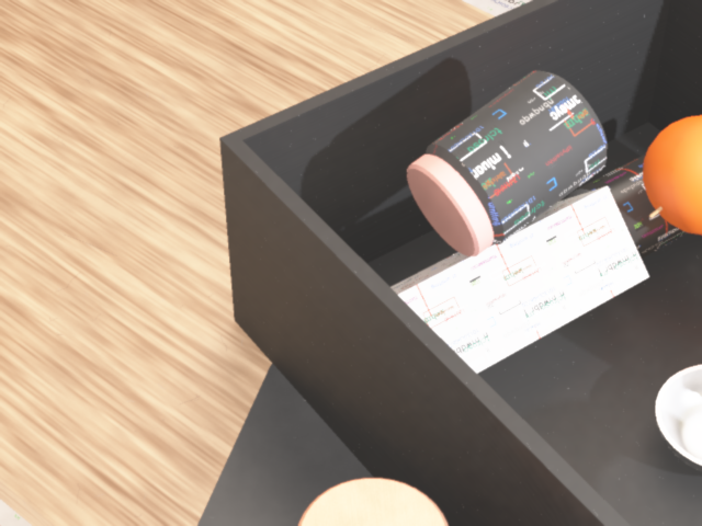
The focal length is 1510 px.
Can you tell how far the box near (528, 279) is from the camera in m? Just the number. 0.99
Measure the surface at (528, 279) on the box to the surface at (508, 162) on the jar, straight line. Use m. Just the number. 0.09
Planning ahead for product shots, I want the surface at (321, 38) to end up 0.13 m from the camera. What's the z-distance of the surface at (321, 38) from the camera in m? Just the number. 1.3
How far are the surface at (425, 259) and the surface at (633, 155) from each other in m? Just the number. 0.21
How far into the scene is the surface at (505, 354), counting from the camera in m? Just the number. 0.97
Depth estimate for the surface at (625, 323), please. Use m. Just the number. 1.06
